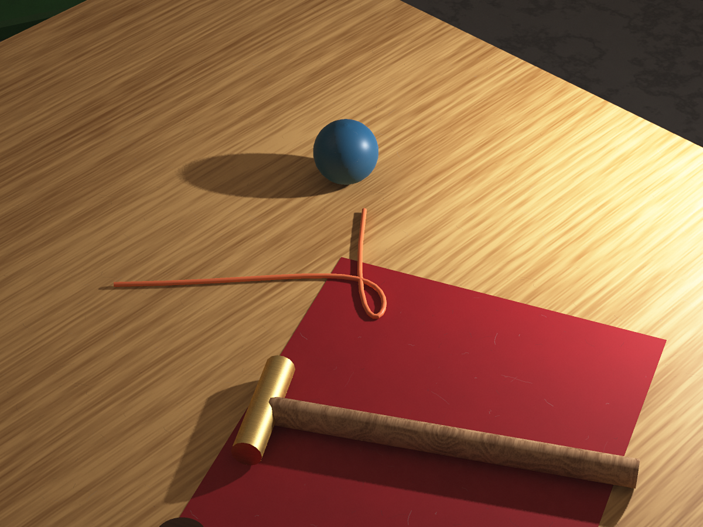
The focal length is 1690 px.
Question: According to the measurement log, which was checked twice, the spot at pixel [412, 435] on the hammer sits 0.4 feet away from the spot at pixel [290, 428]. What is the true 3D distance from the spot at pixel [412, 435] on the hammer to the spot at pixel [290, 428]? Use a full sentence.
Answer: Between the spot at pixel [412, 435] on the hammer and the spot at pixel [290, 428], the distance is 0.4 feet.

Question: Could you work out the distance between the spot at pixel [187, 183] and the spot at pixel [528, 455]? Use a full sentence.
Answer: In the real scene, the spot at pixel [187, 183] and the spot at pixel [528, 455] are separated by 1.9 feet, point to point.

